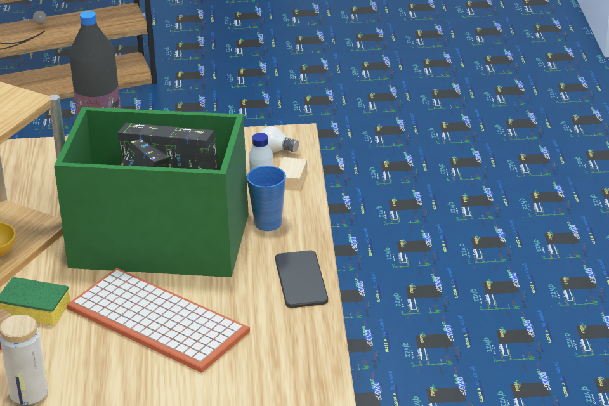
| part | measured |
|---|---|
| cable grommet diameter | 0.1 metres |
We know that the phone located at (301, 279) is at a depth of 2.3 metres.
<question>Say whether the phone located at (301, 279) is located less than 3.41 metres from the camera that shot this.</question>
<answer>yes</answer>
